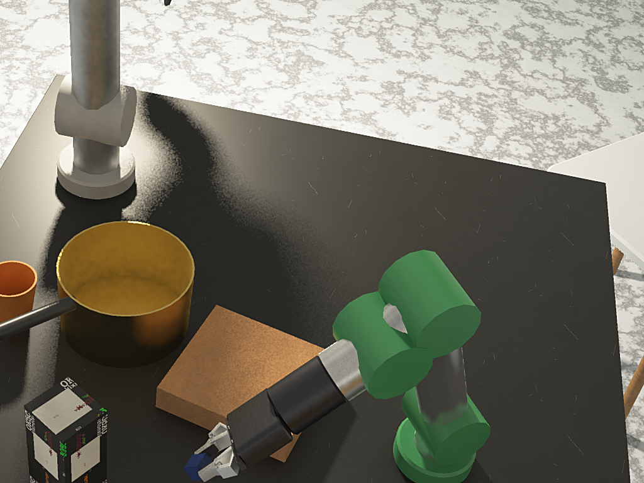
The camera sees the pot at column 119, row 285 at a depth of 5.6 ft.
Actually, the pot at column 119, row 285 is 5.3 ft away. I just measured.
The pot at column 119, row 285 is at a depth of 5.3 ft.
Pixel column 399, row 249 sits 5.8 ft from the camera.
